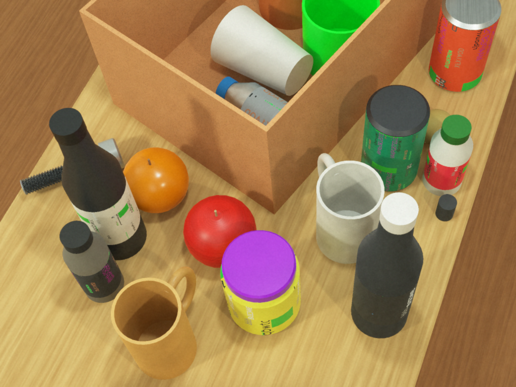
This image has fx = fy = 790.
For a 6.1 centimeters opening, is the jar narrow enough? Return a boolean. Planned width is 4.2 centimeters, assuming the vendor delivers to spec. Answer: False
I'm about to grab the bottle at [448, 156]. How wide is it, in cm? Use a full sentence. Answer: Width-wise, the bottle at [448, 156] comes in at 4.3 centimeters.
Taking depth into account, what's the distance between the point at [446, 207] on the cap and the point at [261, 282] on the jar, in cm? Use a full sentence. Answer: The Euclidean distance from the point at [446, 207] on the cap to the point at [261, 282] on the jar measures 24.1 centimeters.
